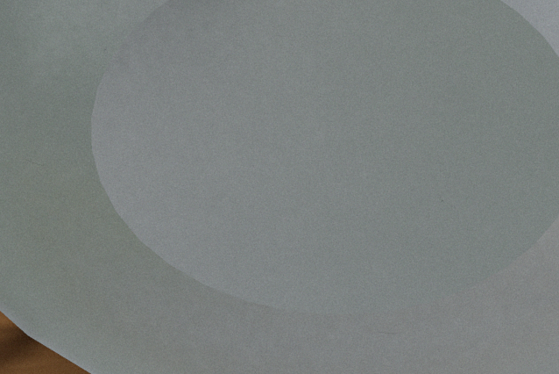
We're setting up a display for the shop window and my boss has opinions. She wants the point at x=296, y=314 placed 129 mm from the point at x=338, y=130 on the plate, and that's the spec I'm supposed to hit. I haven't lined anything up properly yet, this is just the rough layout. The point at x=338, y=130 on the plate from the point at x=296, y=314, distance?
74 mm.
